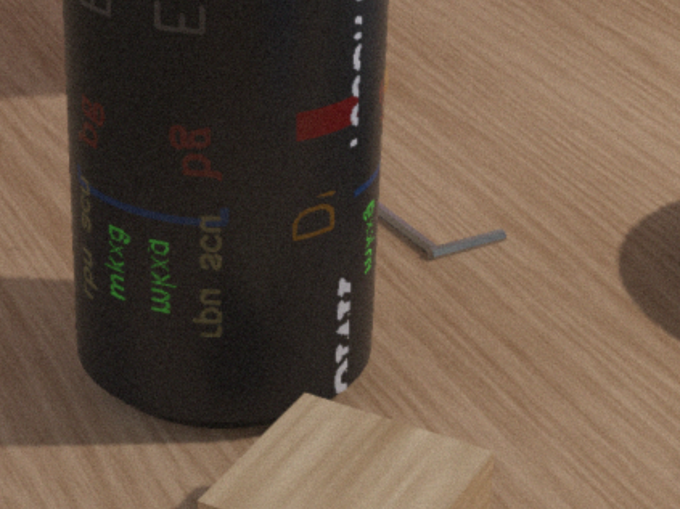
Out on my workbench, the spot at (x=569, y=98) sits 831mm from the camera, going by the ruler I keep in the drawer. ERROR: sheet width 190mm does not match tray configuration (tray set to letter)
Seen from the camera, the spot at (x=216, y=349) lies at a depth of 565mm.
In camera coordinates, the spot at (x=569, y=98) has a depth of 831mm.
